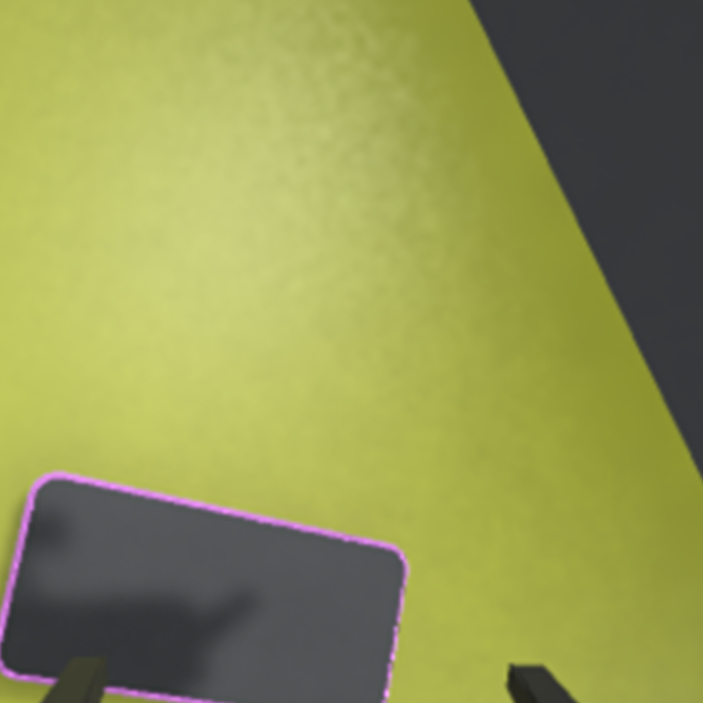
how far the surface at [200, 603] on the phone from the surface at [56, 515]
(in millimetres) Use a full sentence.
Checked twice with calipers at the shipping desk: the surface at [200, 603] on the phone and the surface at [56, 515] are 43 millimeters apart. Measured point to point, the surface at [200, 603] on the phone and the surface at [56, 515] are 43 millimeters apart.
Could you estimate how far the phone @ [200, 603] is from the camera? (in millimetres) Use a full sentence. The z-distance from the camera to the phone @ [200, 603] is 179 millimeters.
